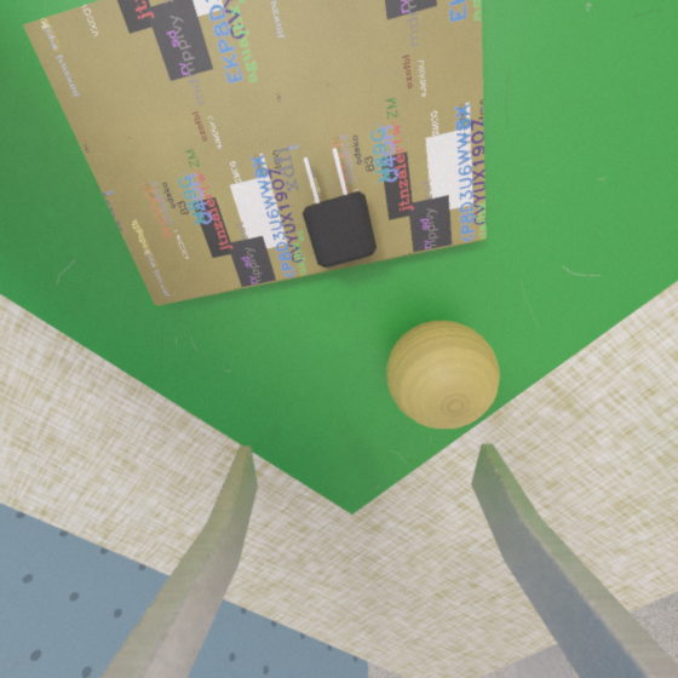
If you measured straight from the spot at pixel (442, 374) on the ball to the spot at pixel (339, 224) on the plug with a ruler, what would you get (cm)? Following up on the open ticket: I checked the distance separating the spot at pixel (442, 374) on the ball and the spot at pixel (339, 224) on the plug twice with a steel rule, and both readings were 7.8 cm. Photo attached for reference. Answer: 7.8 cm
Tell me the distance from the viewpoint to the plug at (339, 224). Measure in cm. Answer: 14.2 cm
